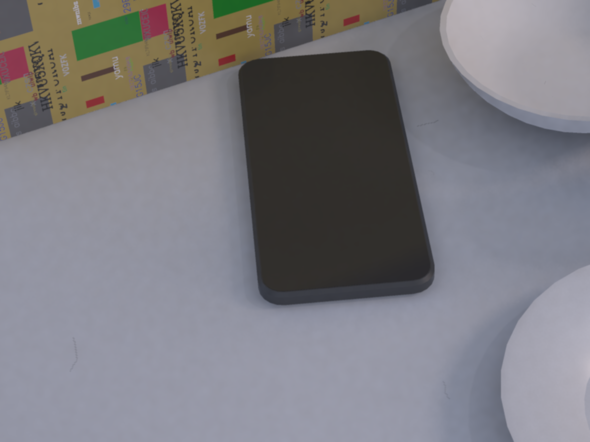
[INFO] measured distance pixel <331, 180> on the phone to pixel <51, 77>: 14 centimetres.
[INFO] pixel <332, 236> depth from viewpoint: 57 centimetres.
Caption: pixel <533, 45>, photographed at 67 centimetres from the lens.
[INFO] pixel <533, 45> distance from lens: 67 centimetres.
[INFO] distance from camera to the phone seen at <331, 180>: 60 centimetres.
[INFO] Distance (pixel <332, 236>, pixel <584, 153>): 13 centimetres.
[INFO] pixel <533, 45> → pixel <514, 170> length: 9 centimetres.
